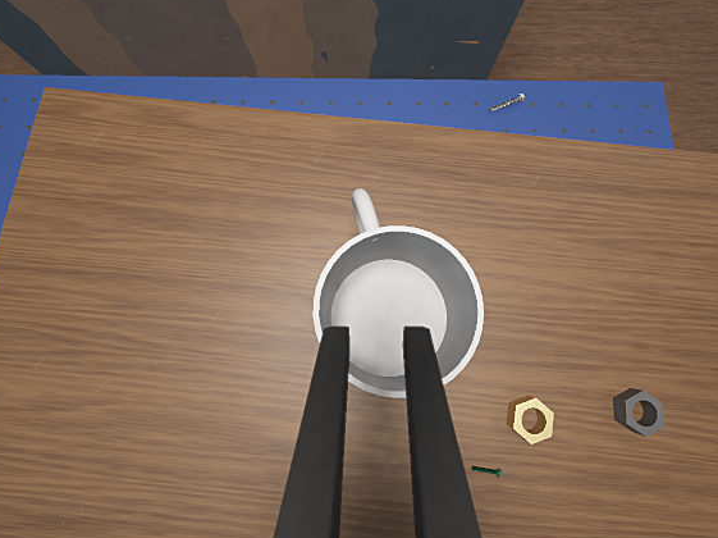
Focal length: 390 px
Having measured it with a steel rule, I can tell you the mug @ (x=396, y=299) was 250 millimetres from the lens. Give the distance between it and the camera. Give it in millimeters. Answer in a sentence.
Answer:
In camera coordinates, the mug @ (x=396, y=299) has a depth of 250 millimetres.
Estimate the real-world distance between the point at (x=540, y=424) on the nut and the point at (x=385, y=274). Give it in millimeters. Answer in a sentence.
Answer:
The direct distance between the point at (x=540, y=424) on the nut and the point at (x=385, y=274) works out to 131 millimetres.
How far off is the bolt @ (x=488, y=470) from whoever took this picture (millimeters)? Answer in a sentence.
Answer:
The camera sees the bolt @ (x=488, y=470) at a depth of 232 millimetres.
